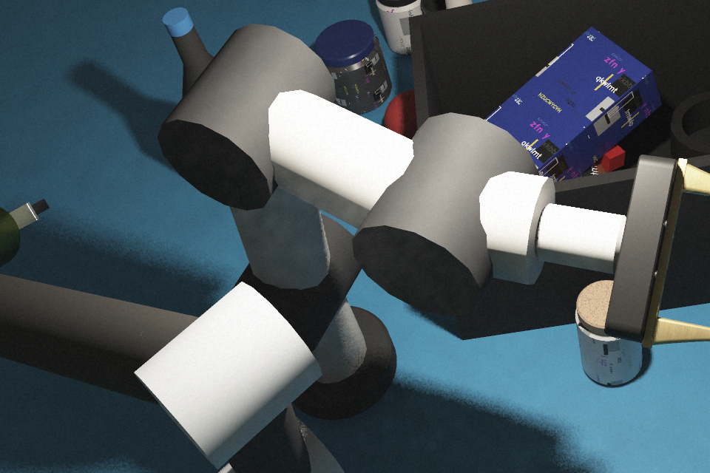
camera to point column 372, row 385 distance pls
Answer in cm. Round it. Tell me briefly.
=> Maybe 104 centimeters.
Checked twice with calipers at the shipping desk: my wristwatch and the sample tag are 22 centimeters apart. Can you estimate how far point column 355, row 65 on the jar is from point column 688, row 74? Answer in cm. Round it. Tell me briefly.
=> Roughly 42 centimeters in a straight line.
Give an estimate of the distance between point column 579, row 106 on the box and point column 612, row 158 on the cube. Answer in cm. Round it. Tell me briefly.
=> Around 8 centimeters, point to point.
